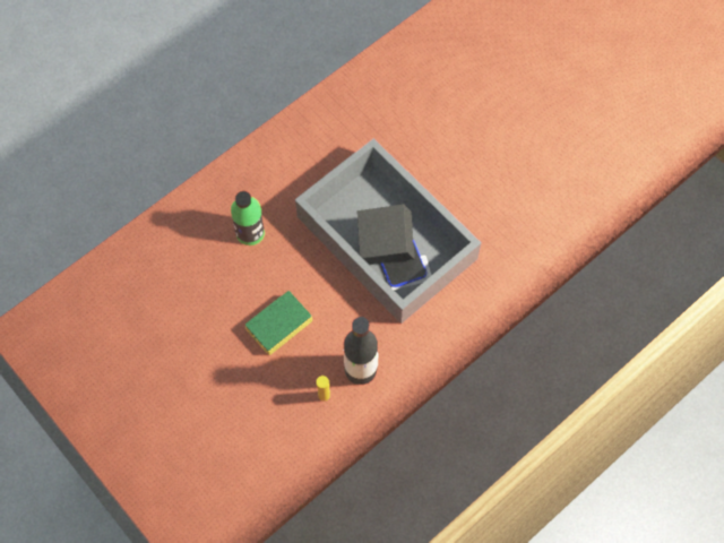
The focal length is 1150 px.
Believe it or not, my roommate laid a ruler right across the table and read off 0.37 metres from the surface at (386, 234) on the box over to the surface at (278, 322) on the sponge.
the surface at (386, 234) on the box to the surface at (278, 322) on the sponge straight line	0.37 metres
